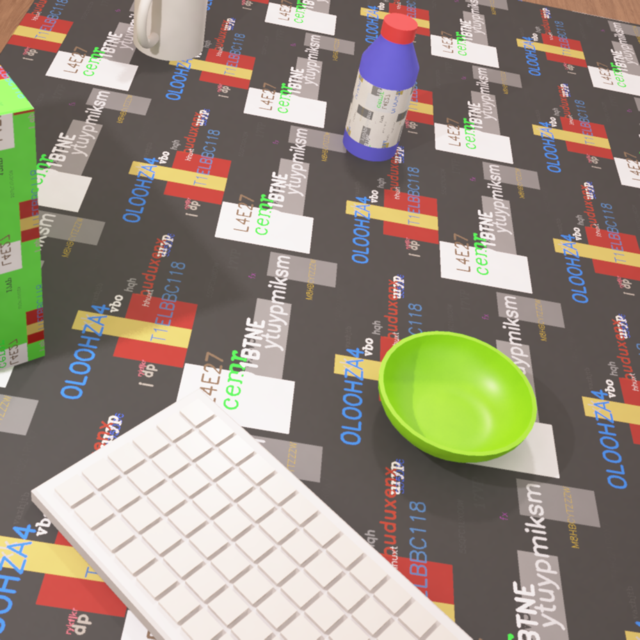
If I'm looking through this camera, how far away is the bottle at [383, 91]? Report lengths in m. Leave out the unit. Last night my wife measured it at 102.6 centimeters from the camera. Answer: 1.026
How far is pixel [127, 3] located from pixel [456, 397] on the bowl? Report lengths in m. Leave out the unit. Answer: 0.751
